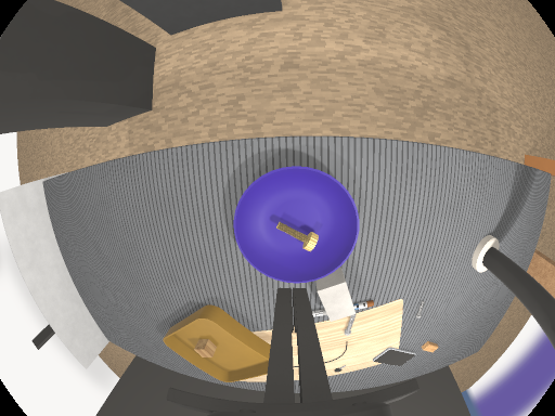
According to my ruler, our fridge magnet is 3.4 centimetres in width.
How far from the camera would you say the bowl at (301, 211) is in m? I'd estimate 0.308 meters.
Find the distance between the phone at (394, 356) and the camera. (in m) I'd estimate 0.395 meters.
